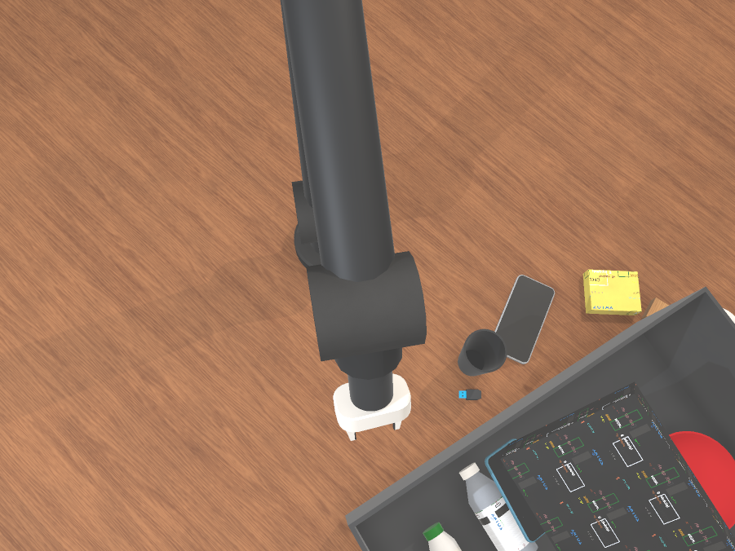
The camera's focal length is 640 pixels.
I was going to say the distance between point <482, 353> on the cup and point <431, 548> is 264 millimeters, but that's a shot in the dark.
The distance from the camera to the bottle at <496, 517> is 950 millimeters.
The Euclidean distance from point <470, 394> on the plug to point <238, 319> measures 406 millimeters.
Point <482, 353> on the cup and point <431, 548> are 317 millimeters apart.
